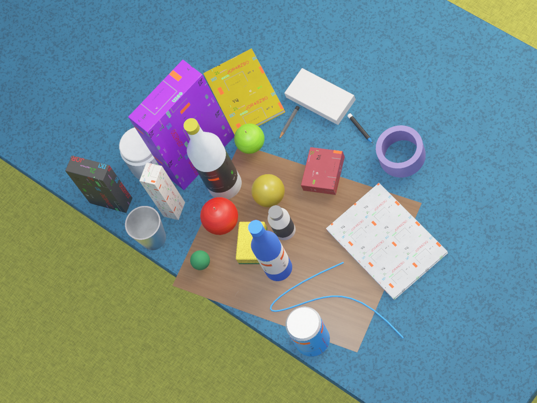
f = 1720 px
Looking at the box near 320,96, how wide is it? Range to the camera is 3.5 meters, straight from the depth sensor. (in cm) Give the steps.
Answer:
Depth = 350.0 cm (your figure)
Edge pixels: (312, 111), (327, 81)
Apparent span = √((327 - 312)² + (111 - 81)²) = 34 px
Physical span = depth · apparent span / focal length = 350.0 · 34 / 1720 = 6.9 cm
